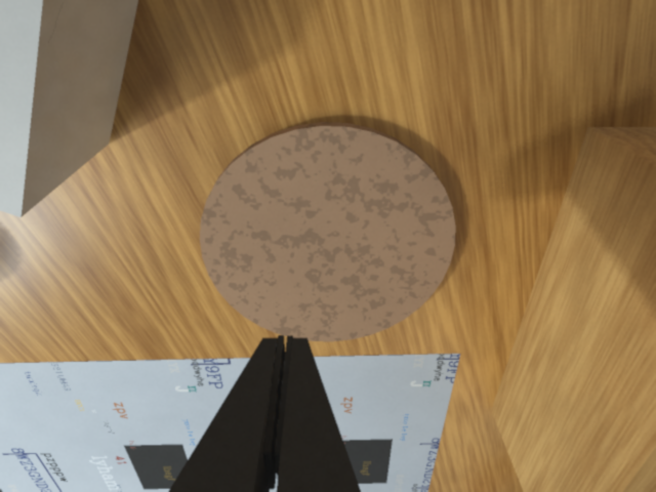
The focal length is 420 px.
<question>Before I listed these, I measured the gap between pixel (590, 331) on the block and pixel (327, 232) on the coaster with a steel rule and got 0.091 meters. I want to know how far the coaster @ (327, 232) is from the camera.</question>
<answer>approximately 0.15 meters</answer>
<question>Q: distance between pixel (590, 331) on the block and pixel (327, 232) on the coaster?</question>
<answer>0.091 meters</answer>
